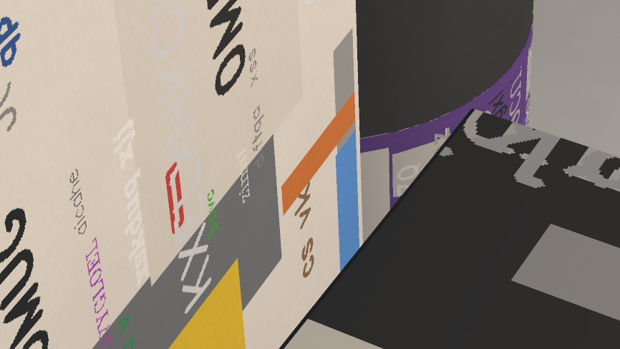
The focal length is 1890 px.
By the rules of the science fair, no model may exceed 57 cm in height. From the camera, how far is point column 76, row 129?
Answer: Close to 20.9 cm.
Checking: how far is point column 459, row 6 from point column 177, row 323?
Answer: Roughly 12.7 cm in a straight line.
